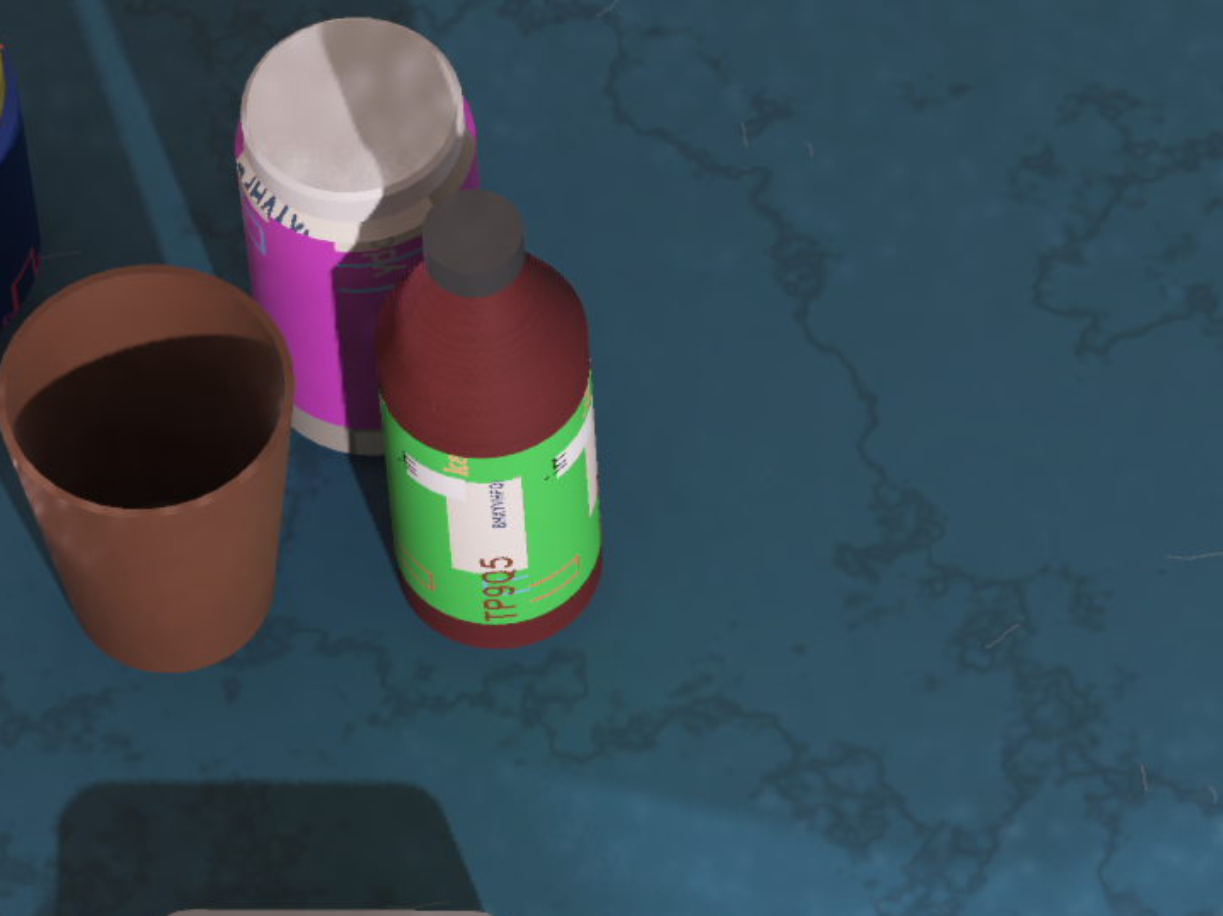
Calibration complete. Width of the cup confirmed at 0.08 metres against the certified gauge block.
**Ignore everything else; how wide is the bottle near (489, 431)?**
0.06 metres

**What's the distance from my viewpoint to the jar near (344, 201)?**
2.66 metres

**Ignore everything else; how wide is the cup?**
0.08 metres

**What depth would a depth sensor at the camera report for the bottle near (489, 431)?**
2.63 metres

